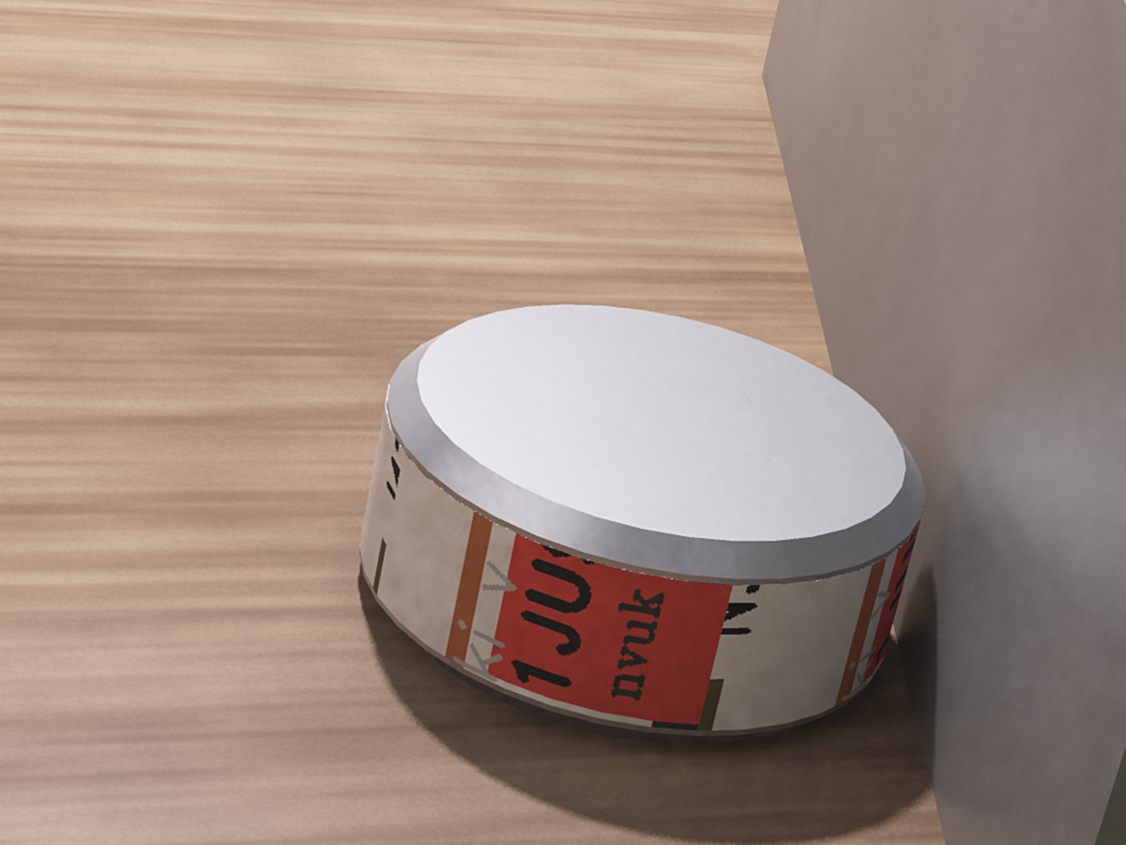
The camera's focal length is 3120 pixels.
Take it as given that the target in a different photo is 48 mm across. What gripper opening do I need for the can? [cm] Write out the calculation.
Distance: about 47.5 cm
Endpoints: (373, 476), (905, 573)
Size in pixels = sqrt((905 - 373)^2 + (573 - 476)^2) = 541 px
Physical size = distance * size in pixels / focal length = 47.5 * 541 / 3120 = 8.2 cm
